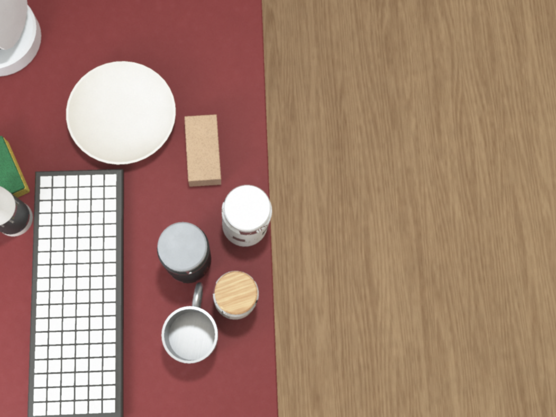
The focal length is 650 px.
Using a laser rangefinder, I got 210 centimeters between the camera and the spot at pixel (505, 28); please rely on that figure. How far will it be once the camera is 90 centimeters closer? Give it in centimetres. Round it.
120 centimeters

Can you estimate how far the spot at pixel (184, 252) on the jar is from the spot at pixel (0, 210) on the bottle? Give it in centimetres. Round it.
26 centimeters

